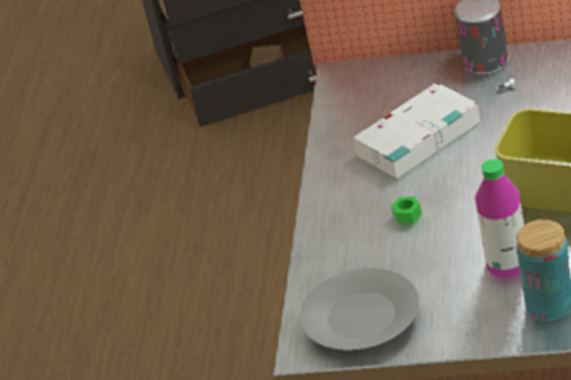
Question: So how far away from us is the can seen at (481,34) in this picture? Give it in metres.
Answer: 3.24

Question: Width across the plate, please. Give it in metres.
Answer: 0.16

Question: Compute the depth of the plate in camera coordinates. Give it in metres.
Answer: 2.87

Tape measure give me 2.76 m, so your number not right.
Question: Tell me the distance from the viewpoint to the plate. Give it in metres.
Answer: 2.76

